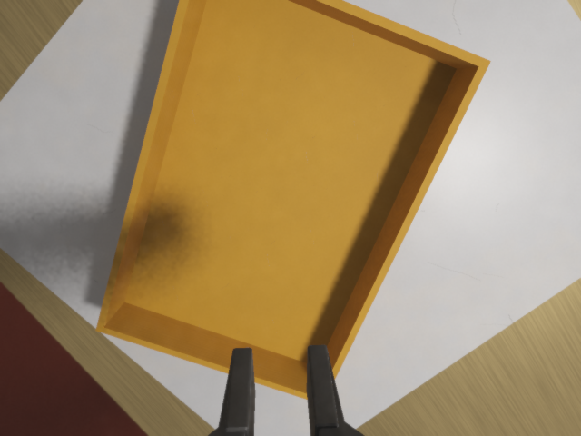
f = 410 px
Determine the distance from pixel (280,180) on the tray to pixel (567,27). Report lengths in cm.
~19 cm
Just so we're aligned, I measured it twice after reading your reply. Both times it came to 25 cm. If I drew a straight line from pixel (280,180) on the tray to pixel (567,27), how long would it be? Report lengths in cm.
25 cm
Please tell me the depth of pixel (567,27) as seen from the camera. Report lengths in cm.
~31 cm
